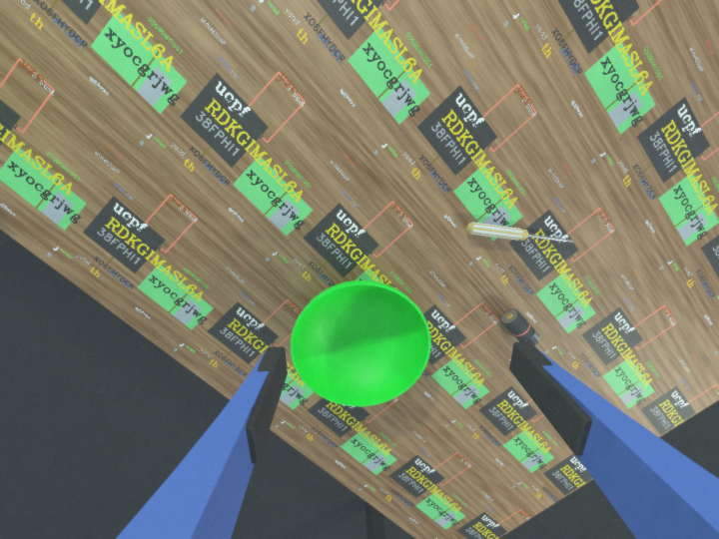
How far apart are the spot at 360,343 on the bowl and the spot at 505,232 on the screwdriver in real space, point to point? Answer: Approx. 235 mm
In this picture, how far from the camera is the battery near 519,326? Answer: Approx. 391 mm
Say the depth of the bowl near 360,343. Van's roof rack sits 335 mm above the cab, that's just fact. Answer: Approx. 414 mm
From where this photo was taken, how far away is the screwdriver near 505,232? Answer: Approx. 366 mm
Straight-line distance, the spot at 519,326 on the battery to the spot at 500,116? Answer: Approx. 258 mm
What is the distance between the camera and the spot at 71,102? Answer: Approx. 319 mm
